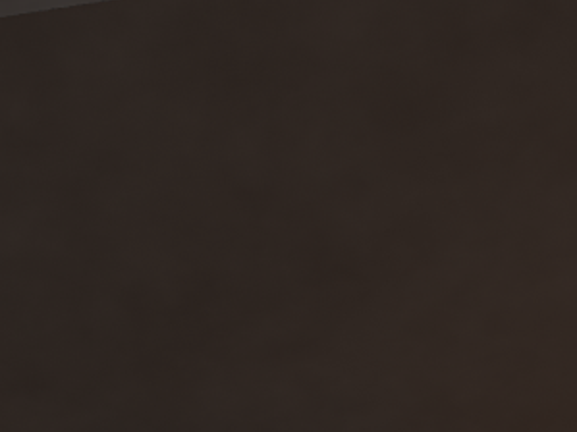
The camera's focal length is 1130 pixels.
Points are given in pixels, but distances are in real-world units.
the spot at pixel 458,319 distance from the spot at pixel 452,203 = 7.1 cm.
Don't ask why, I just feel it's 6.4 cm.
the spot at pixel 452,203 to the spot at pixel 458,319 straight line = 7.1 cm.
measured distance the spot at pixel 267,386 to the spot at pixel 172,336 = 5.8 cm.
